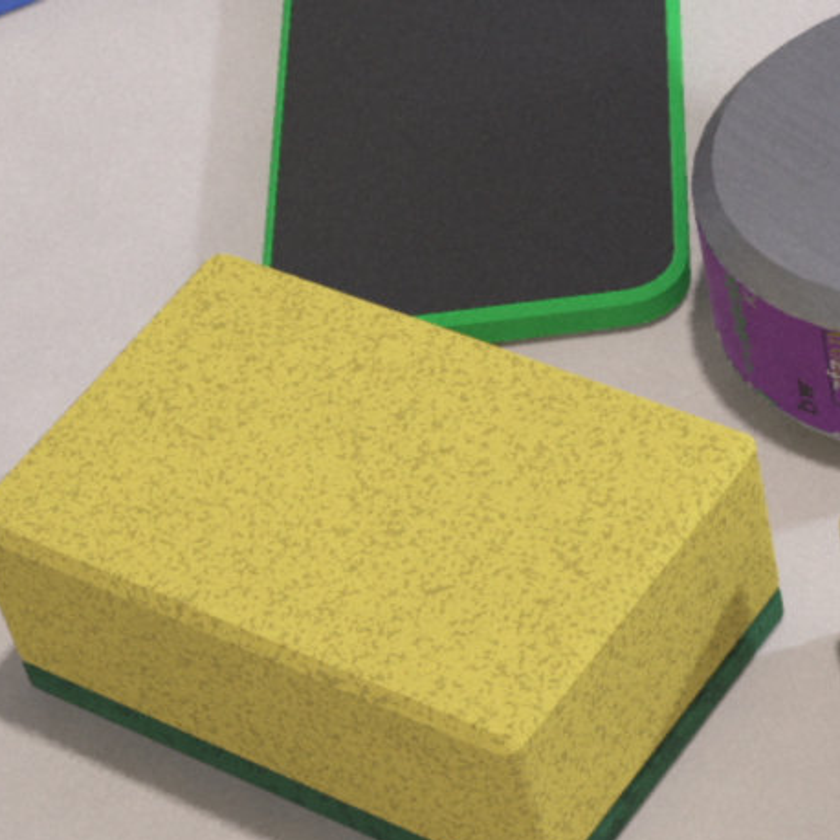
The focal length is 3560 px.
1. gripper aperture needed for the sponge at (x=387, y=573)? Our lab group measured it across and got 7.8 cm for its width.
7.8 cm, going by the figure you gave.
